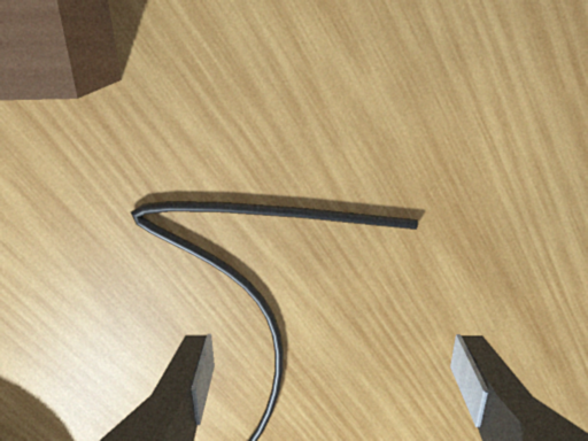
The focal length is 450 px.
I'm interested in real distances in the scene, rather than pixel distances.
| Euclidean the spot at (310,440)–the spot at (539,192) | 197 mm. |
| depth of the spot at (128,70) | 190 mm. |
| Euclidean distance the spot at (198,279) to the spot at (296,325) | 59 mm. |
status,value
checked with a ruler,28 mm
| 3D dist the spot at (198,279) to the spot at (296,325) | 28 mm. |
